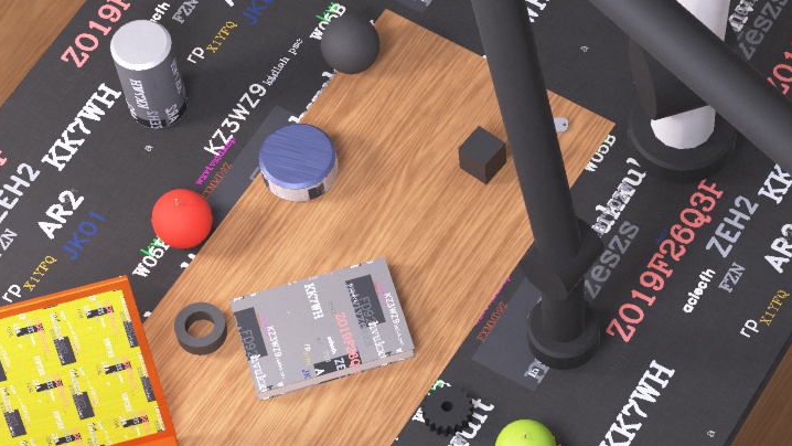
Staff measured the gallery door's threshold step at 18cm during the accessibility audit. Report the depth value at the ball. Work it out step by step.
Actual span ≈ 6.5 cm
Endpoints: (321, 44), (380, 44)
Span in pixels = 380 - 321 = 59 px
Focal length ≈ 2300 px
Depth = focal length · actual span / span in pixels = 2300 · 6.5 / 59 = 253.4 cm
